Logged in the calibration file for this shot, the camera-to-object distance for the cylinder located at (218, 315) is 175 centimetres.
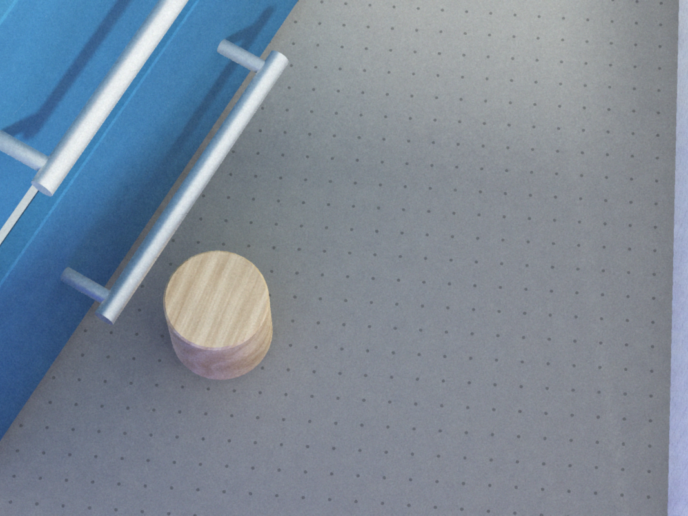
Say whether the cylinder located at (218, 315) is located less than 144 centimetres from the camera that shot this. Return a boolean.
False

